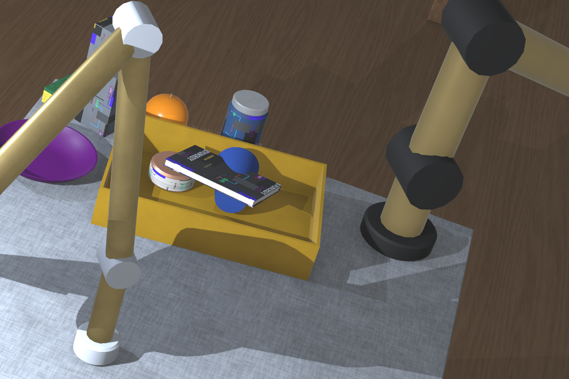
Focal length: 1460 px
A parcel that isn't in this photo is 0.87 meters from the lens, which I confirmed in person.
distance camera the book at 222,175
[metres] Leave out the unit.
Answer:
2.53
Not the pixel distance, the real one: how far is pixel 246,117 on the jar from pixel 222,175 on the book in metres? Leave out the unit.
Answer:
0.17
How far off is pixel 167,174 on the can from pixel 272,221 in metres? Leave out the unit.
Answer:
0.2
